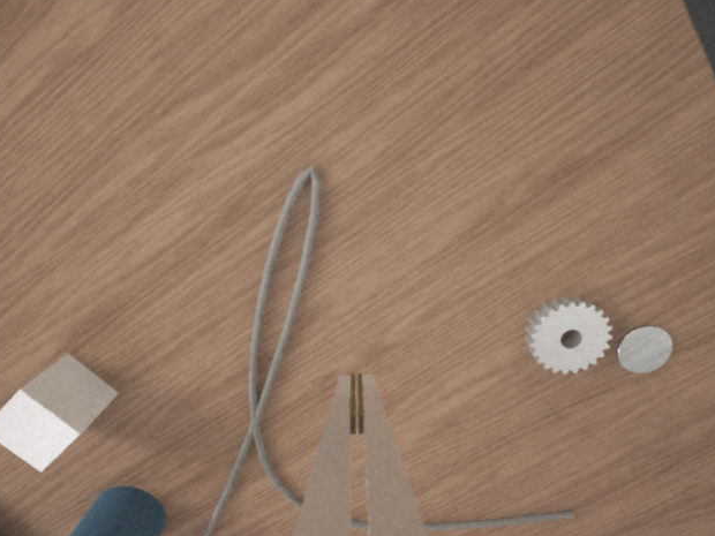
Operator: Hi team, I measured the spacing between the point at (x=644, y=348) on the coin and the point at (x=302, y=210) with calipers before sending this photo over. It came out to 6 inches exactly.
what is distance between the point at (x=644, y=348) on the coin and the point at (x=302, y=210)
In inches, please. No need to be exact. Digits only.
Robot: 6
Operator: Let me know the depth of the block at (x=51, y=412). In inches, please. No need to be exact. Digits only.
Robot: 6
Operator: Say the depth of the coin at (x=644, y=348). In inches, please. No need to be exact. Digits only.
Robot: 7
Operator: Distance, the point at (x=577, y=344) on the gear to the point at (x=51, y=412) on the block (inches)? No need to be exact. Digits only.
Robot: 8
